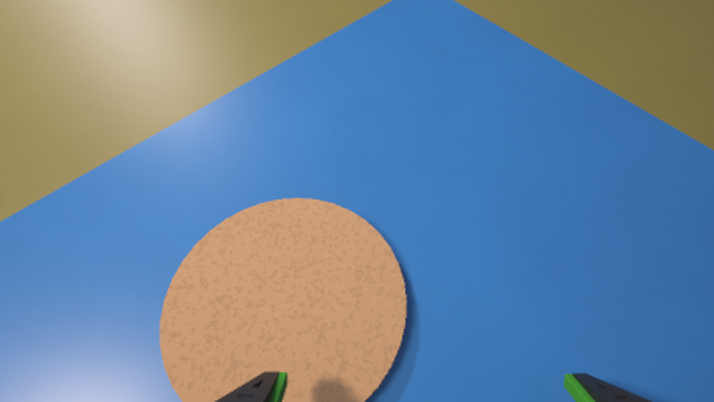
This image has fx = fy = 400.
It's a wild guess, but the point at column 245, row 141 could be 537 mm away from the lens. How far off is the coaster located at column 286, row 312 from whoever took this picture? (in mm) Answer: 151 mm.
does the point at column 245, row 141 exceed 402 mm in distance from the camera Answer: No.
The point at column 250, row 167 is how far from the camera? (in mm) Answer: 192 mm.
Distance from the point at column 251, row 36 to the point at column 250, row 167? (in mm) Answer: 98 mm.
